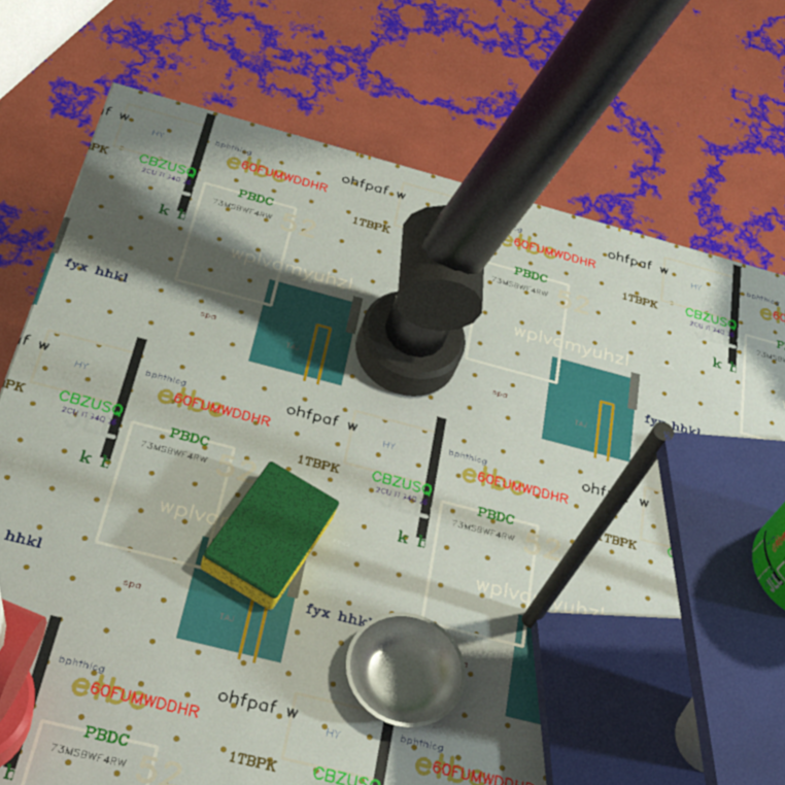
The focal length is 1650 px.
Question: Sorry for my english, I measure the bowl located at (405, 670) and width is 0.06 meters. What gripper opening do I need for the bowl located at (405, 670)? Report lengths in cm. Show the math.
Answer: Real span = 6.0 cm (as stated)
There's nothing to calculate: the width is 6.0 cm.
